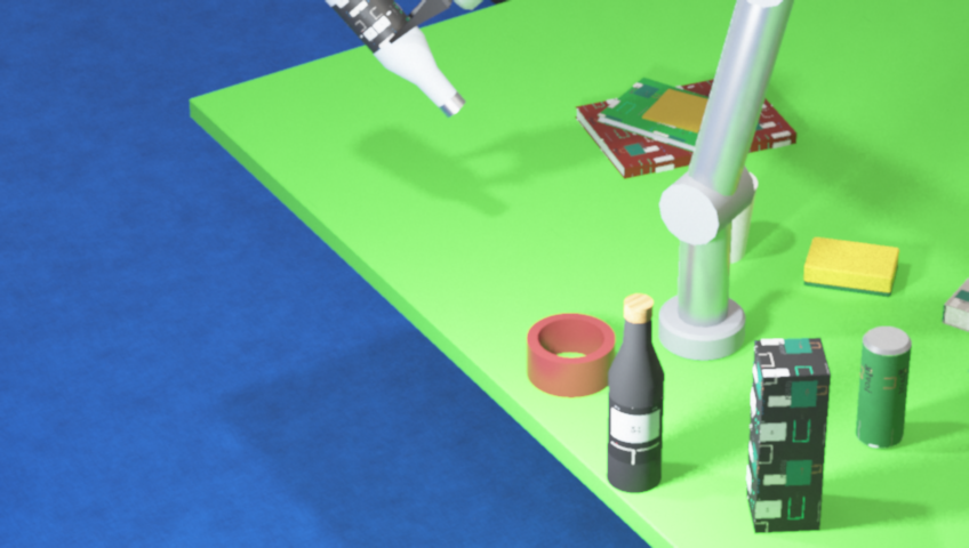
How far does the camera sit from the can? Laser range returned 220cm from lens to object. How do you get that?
Distance from the camera = 220.0 cm (given)
So the depth is 220.0 cm.
